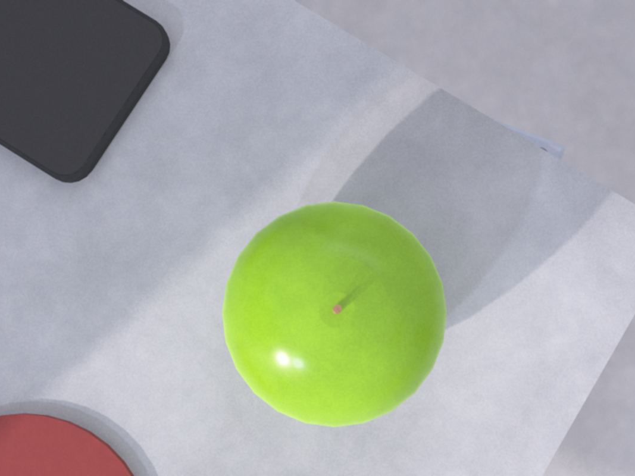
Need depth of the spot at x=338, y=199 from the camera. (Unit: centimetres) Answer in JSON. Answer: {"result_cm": 32.8}
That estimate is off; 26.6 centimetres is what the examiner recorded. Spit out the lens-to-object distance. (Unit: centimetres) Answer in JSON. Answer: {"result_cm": 26.6}
